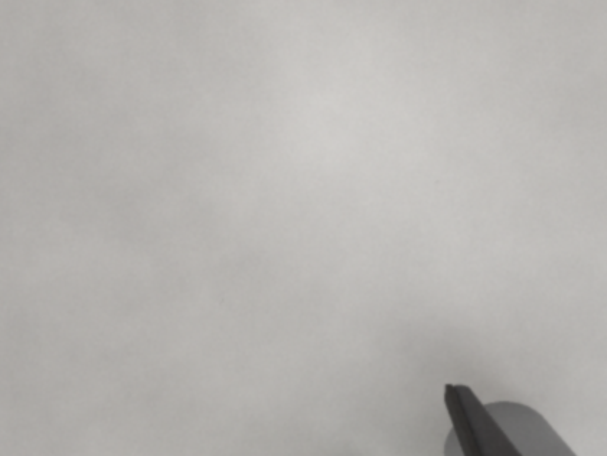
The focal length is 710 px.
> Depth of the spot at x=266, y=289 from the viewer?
316mm.
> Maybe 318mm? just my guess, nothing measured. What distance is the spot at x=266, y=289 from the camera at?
The spot at x=266, y=289 sits about 316mm away.
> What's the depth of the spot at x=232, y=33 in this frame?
That's 275mm.
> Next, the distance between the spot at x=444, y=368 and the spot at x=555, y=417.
It's about 61mm.
